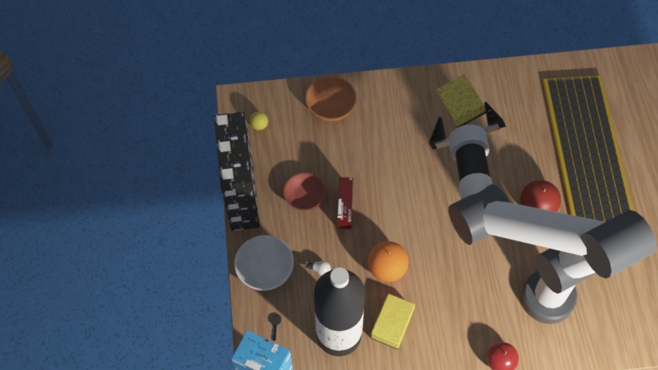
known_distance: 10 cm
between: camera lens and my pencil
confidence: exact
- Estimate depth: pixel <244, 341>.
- roughly 166 cm
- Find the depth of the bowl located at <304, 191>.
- roughly 196 cm
